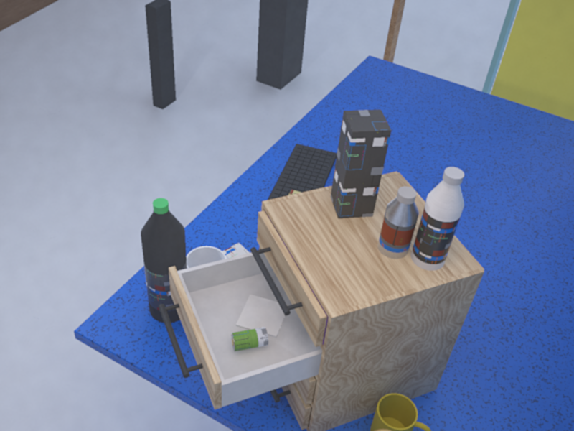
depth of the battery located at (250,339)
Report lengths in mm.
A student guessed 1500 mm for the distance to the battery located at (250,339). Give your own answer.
1105 mm

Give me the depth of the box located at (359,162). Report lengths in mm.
1064 mm

